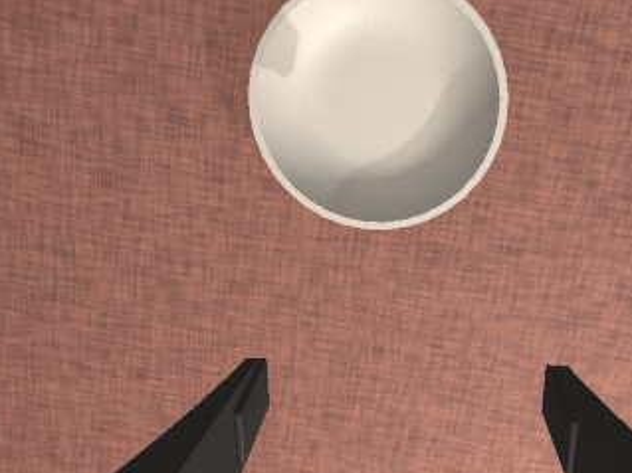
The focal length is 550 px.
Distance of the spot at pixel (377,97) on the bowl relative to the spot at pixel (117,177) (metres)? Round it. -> 0.12m
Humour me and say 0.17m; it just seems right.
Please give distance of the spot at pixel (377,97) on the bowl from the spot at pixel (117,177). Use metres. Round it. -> 0.12m
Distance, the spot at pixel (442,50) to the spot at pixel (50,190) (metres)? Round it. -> 0.18m
